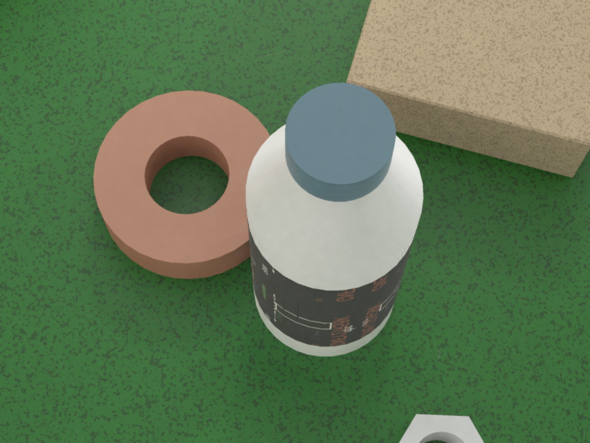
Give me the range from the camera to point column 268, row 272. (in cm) The camera is 38 cm from point column 268, row 272.
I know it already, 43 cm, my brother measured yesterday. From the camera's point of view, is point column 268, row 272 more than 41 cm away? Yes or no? yes
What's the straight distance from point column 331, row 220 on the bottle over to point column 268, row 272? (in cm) 6 cm
